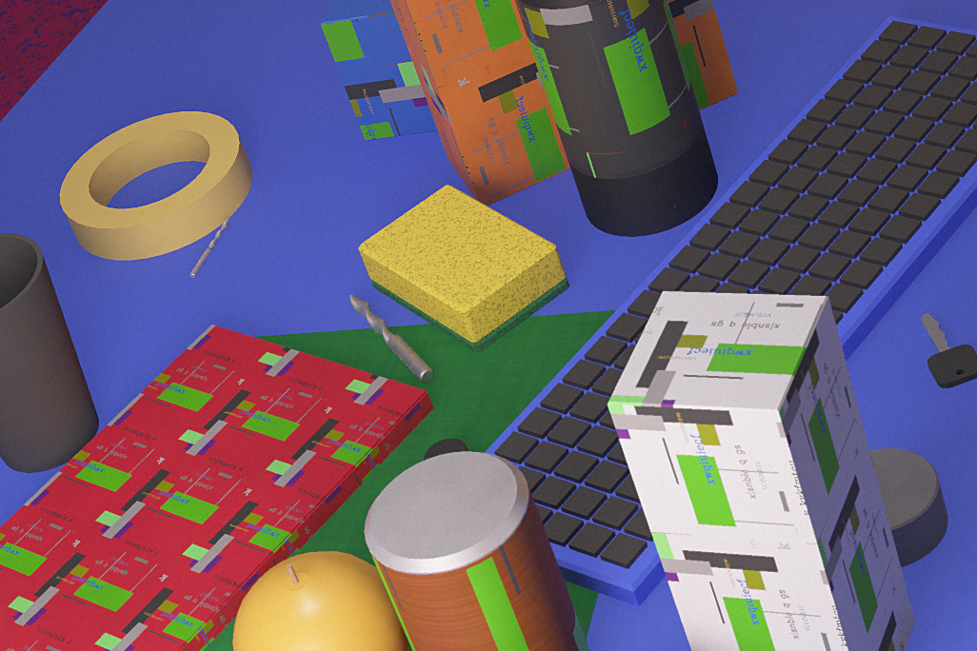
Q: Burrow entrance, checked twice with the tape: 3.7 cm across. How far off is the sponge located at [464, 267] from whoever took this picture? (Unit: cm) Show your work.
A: Real size ≈ 7.2 cm
Endpoints: (429, 321), (498, 212)
Size in the image = √((498 − 429)² + (321 − 212)²) = 129 px
Focal length ≈ 2710 px
Distance = focal length × real size / size in the image = 2710 × 7.2 / 129 = 151.3 cm
